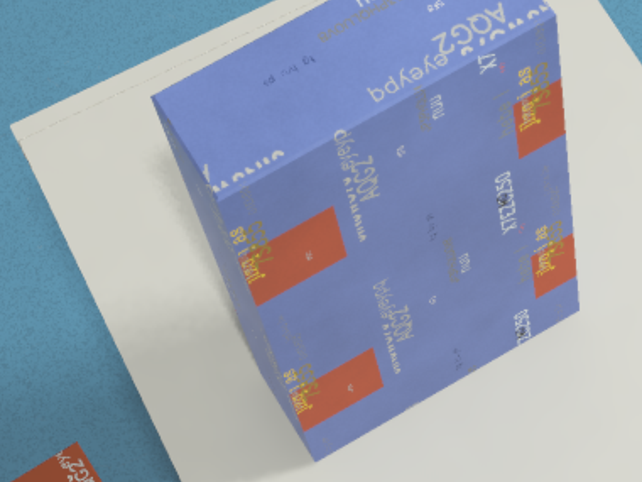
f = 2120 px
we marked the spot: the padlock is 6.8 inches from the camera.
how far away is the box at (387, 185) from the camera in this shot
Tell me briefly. Somewhere near 20.7 inches.
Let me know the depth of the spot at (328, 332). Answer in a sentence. The spot at (328, 332) sits about 22.4 inches away.
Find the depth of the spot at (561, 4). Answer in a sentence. I'd estimate 27.4 inches.
